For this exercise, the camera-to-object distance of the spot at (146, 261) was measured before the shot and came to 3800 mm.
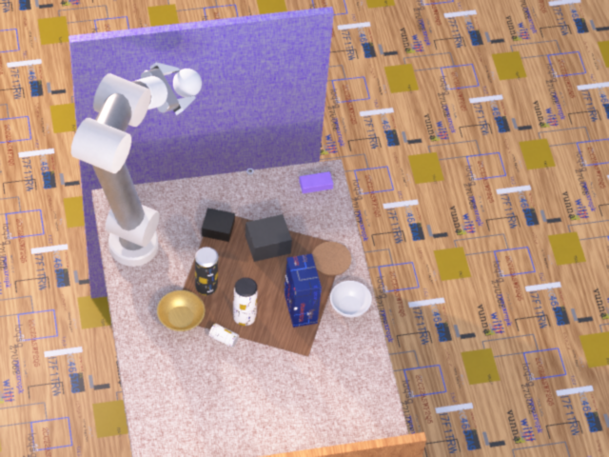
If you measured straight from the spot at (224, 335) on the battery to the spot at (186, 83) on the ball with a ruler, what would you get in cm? About 50 cm
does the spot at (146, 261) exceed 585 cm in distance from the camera Nope
